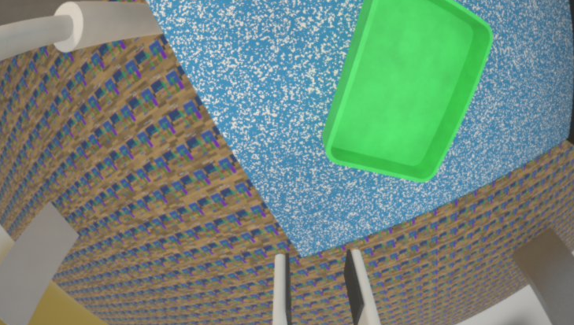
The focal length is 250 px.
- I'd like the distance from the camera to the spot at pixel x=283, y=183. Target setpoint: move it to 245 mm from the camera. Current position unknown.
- The camera is 450 mm from the spot at pixel x=283, y=183.
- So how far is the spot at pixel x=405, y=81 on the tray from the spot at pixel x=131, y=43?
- About 1301 mm apart.
